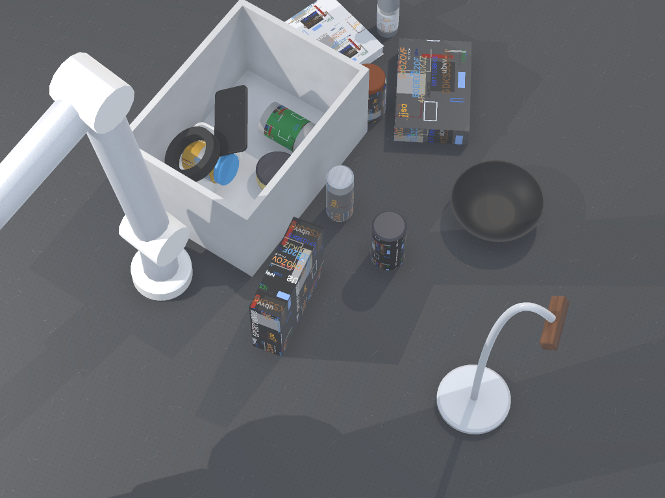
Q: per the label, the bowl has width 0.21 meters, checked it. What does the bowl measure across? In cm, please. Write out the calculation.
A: Actual size = 21.0 cm (from the question)
There's nothing to calculate: the width is 21.0 cm.
